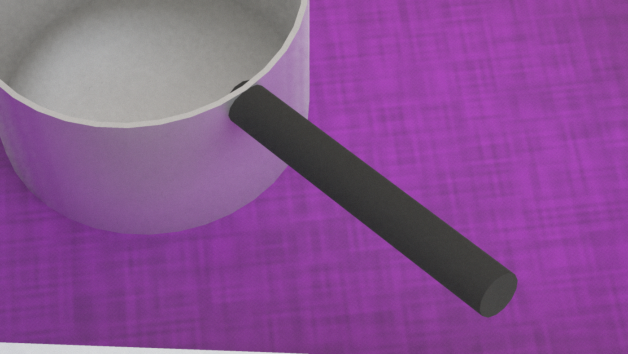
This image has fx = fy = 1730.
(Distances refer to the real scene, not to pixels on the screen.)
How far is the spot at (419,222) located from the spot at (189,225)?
The distance is about 17.5 cm.

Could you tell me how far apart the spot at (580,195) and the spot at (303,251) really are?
Around 14.5 cm, point to point.

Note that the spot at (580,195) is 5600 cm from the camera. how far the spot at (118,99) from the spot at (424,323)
Straight line: 20.8 cm.

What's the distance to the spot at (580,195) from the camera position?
Roughly 88 cm. The 5600 cm figure must have the wrong number or unit.

